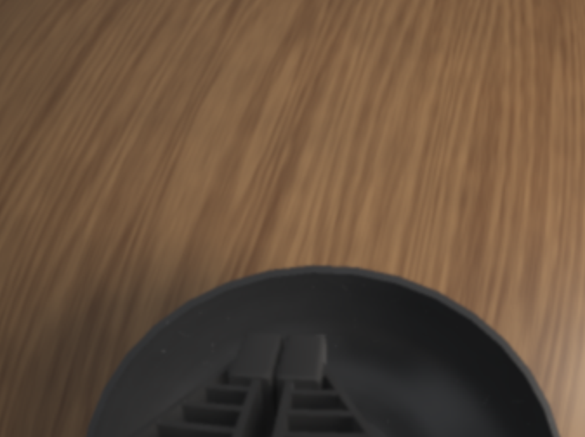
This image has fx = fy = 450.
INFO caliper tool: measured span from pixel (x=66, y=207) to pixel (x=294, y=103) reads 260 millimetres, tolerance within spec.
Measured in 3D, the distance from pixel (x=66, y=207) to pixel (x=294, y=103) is 260 millimetres.
